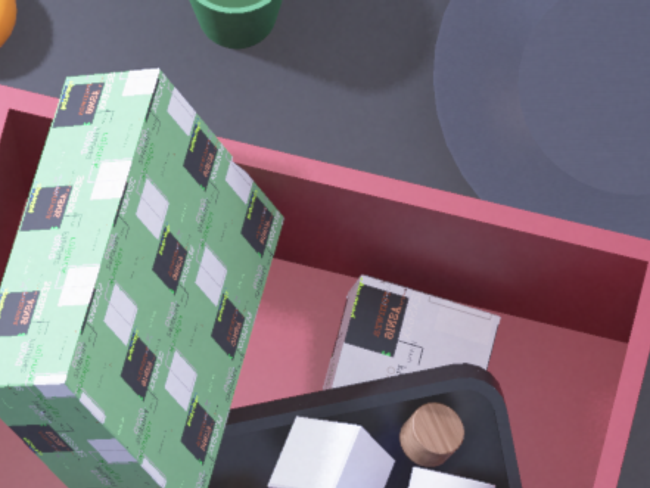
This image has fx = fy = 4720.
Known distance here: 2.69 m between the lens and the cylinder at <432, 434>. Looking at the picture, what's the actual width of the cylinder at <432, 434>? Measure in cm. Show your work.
Depth = 269.0 cm, as given
Edge pixels: (409, 457), (454, 412)
Size in the image = √((454 - 409)² + (457 - 412)²) = 64 px
Actual size = depth · size in the image / focal length = 269.0 · 64 / 4720 = 3.6 cm
